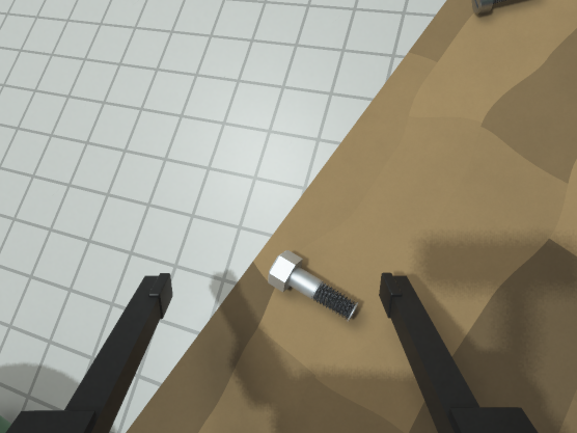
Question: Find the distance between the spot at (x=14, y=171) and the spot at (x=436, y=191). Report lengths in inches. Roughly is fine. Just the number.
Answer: 12

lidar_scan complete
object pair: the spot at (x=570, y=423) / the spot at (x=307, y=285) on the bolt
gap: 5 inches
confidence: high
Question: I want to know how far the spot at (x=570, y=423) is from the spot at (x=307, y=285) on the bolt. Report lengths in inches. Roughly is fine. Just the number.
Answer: 5

